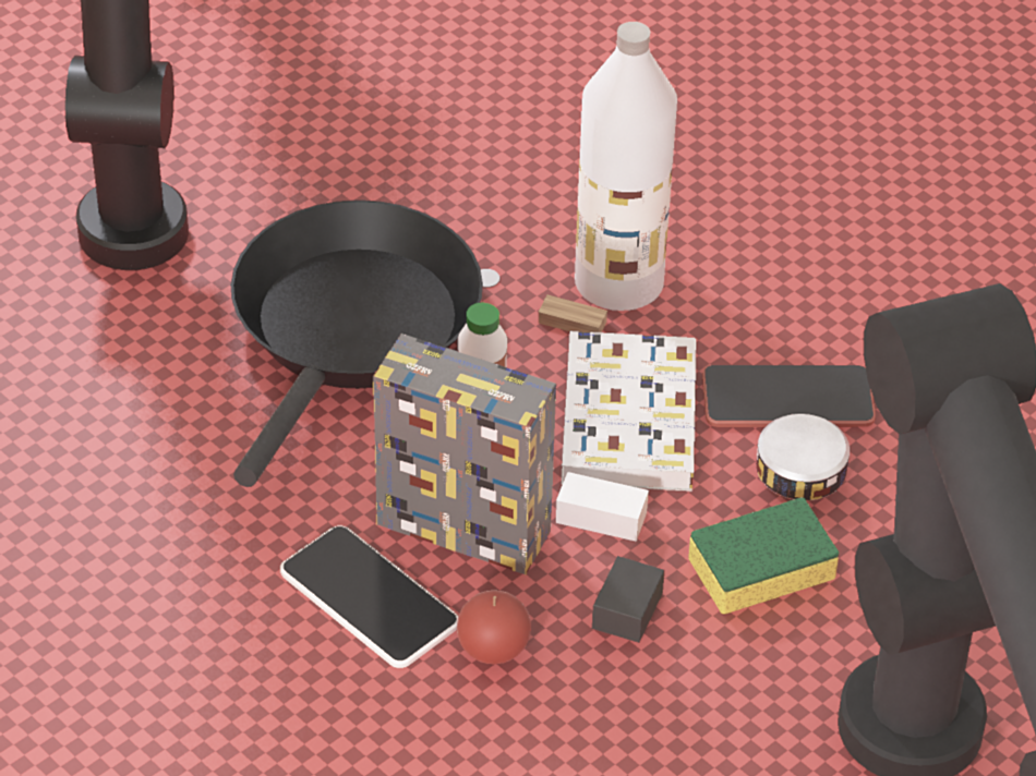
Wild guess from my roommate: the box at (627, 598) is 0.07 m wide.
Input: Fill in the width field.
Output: 0.05 m
